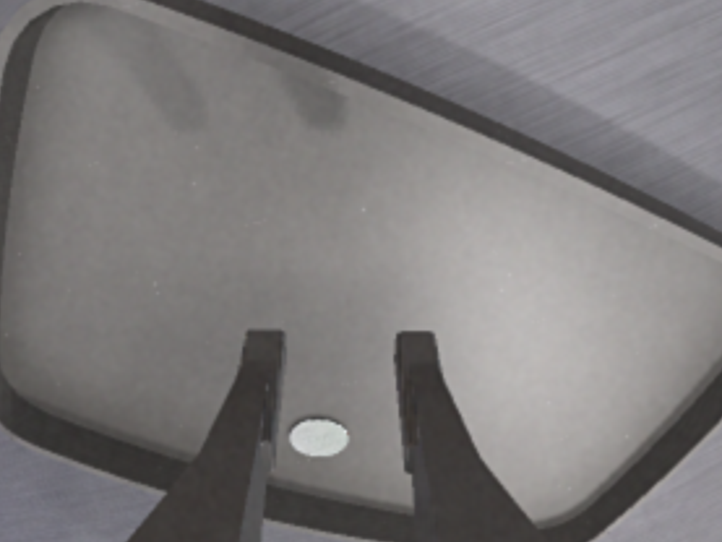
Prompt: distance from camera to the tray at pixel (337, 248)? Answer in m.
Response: 0.18 m

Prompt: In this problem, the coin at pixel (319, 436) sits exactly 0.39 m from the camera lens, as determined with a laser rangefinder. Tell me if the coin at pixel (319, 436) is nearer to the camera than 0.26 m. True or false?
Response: false

